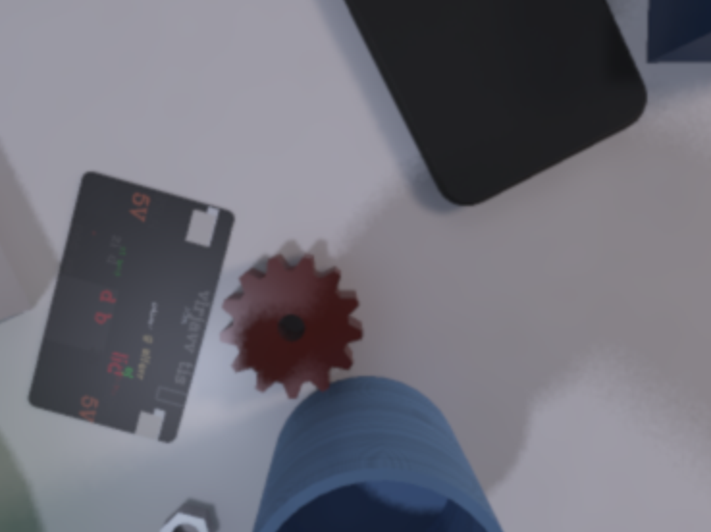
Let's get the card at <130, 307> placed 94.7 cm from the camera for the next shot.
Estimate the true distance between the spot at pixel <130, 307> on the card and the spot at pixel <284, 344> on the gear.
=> A string stretched from the spot at pixel <130, 307> on the card to the spot at pixel <284, 344> on the gear would measure 5.9 cm.
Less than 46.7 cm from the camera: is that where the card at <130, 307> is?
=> Yes
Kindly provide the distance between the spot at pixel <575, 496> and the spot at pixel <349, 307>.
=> A straight line from the spot at pixel <575, 496> to the spot at pixel <349, 307> would be 11.1 cm long.
